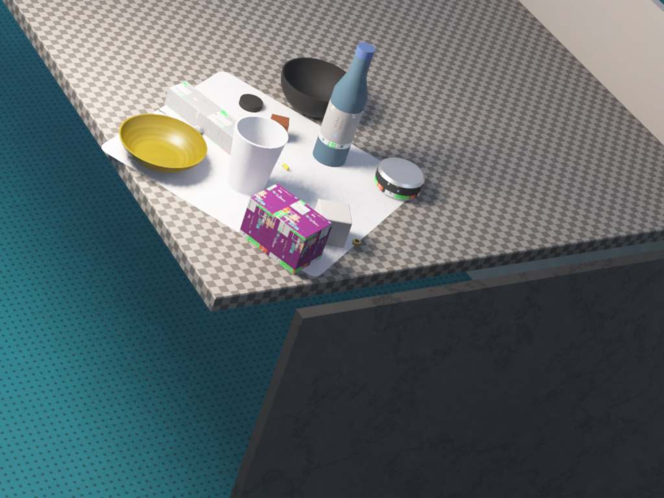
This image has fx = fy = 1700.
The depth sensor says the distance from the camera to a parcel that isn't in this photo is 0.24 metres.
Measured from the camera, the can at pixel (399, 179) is 2.93 metres away.
